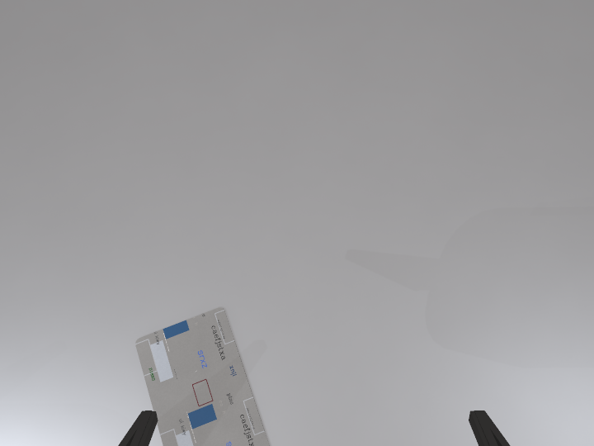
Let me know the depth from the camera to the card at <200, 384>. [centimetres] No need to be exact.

~26 cm

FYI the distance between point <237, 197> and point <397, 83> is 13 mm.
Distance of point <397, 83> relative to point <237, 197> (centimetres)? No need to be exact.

That 13 mm doesn't fit this picture. I'd estimate 13 cm.

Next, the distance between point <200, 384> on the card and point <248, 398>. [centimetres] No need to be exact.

~3 cm

